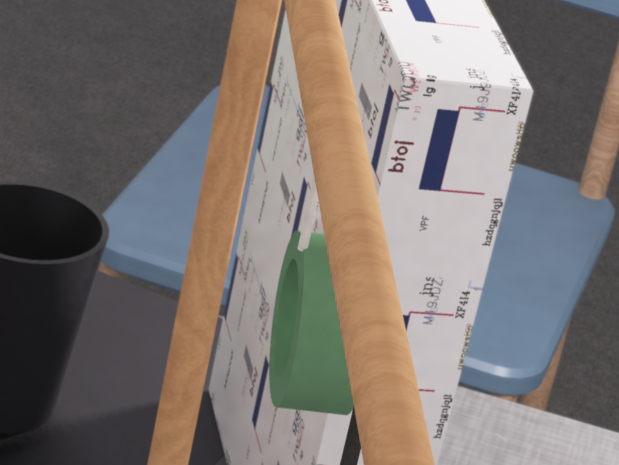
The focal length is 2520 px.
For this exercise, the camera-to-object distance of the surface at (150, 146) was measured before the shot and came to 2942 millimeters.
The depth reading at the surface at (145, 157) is 2917 millimeters.
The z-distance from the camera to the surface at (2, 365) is 952 millimeters.
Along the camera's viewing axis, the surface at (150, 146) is 2942 millimeters out.
